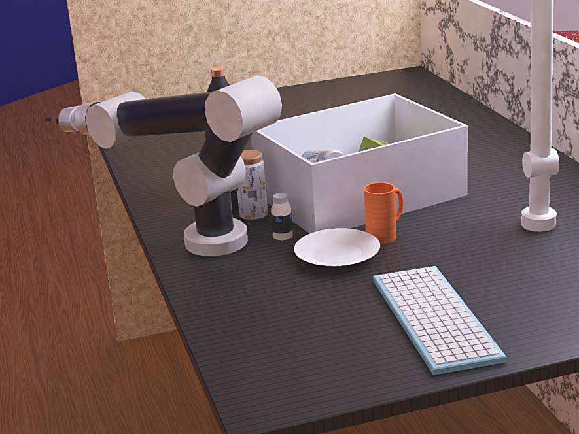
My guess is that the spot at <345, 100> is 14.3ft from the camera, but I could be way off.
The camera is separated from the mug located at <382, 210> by 7.3ft.
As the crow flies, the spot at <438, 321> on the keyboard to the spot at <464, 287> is 0.5ft.
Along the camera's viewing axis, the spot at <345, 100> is 10.4ft out.
